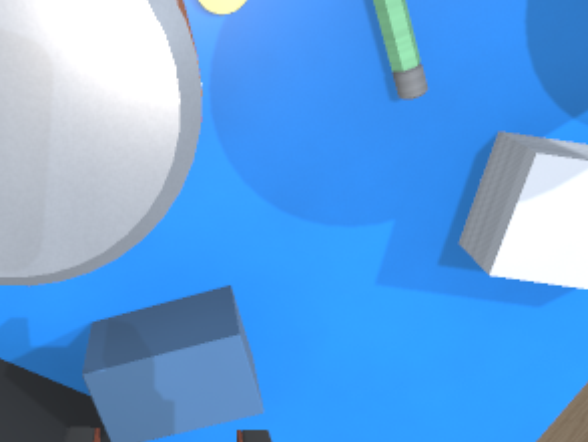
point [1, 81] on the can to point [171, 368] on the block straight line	13.8 centimetres
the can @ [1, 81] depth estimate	10.9 centimetres
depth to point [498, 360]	28.9 centimetres
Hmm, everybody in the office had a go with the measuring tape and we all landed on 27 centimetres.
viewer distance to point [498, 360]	27 centimetres
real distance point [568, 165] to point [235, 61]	10.2 centimetres
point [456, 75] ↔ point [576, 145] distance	4.5 centimetres
